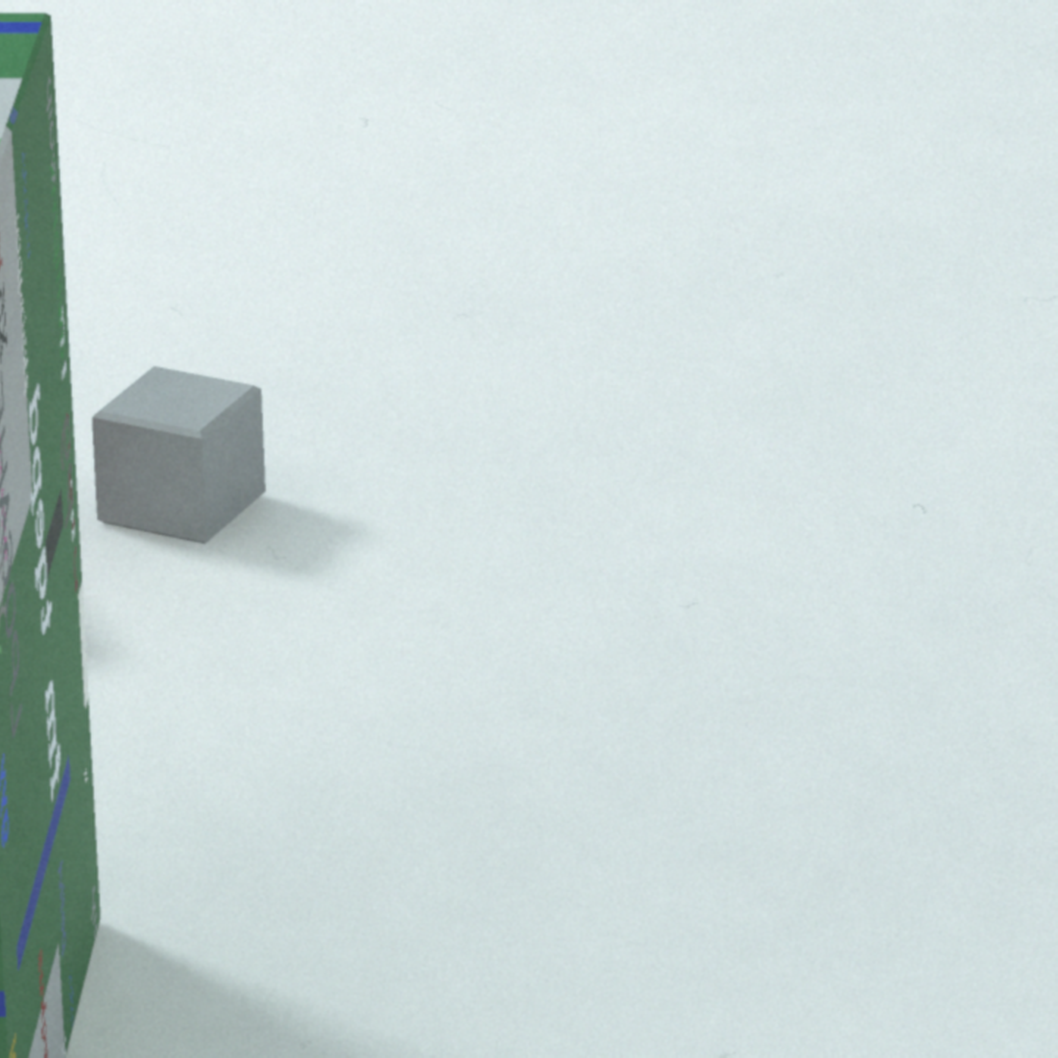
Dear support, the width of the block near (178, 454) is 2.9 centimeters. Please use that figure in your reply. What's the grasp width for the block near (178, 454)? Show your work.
Actual size: about 2.9 cm (from the question)
No estimate is needed, so the answer is 2.9 cm.
